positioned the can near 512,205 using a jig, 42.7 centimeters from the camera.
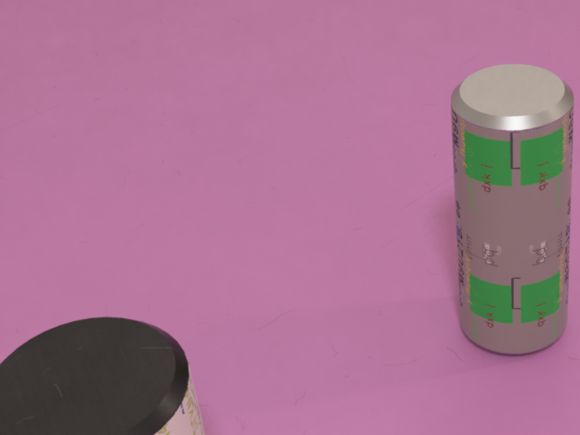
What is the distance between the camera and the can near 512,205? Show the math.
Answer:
Distance from the camera ≈ 42.7 cm (given)
No estimate is needed, so the answer is 42.7 cm.
